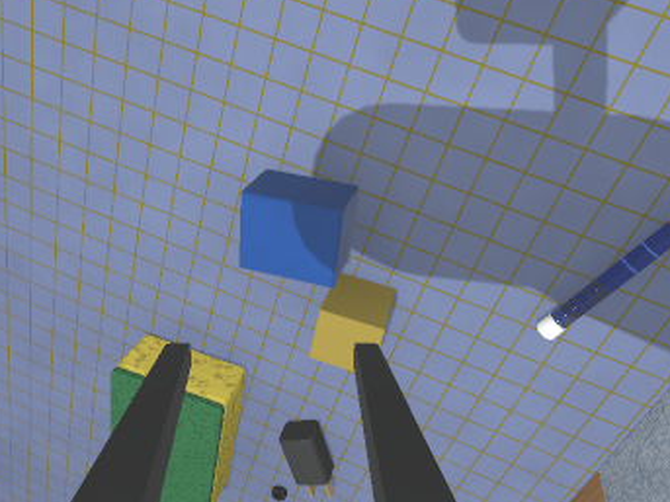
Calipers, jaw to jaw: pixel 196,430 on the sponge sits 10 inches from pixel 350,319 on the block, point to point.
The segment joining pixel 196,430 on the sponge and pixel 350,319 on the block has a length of 10 inches.
